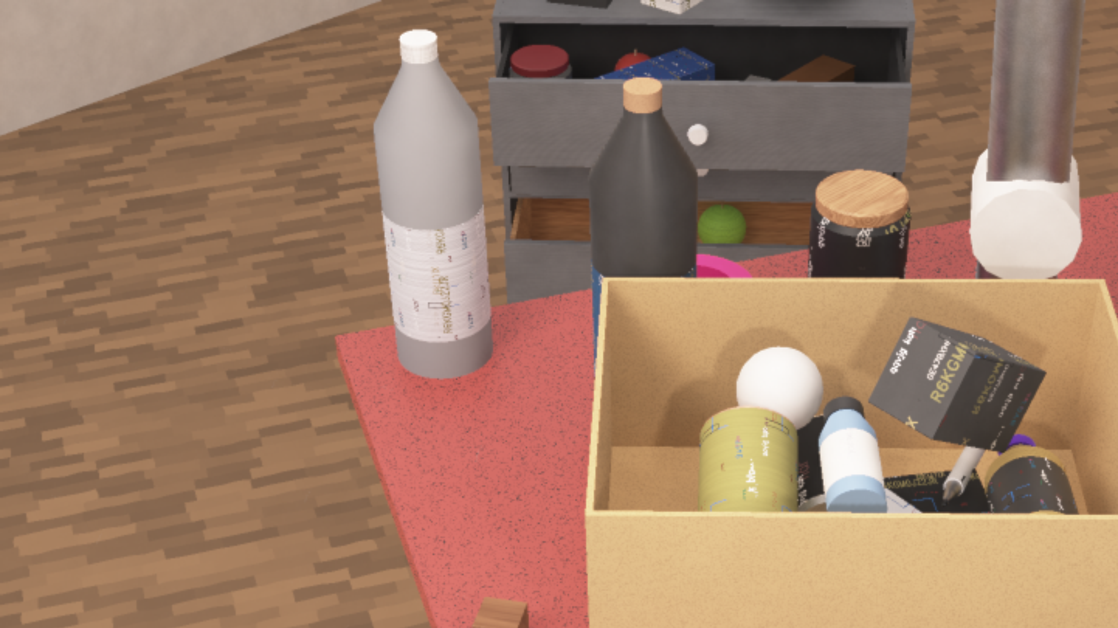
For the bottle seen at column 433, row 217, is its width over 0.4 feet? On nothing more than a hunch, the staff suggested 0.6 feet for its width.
No.

